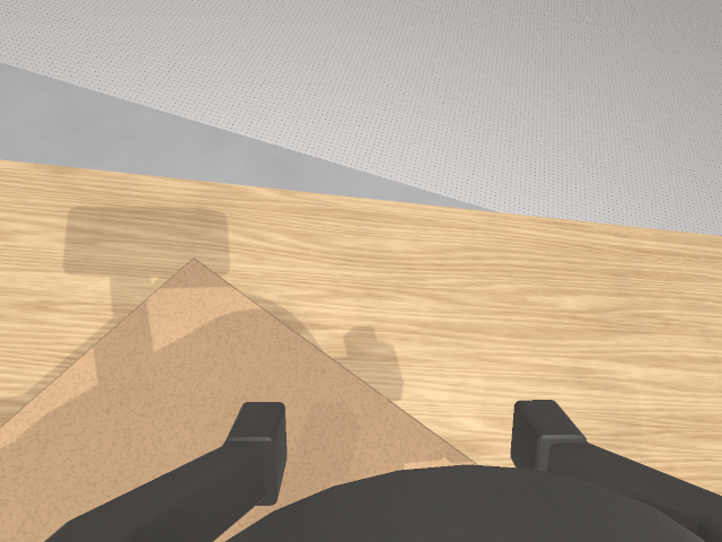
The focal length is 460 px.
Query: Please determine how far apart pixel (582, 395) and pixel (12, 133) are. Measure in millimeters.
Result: 327 mm
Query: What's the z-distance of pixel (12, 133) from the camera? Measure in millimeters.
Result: 250 mm
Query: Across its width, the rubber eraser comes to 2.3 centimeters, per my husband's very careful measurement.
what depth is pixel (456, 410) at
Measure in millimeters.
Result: 213 mm
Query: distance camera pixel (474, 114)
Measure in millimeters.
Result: 1579 mm
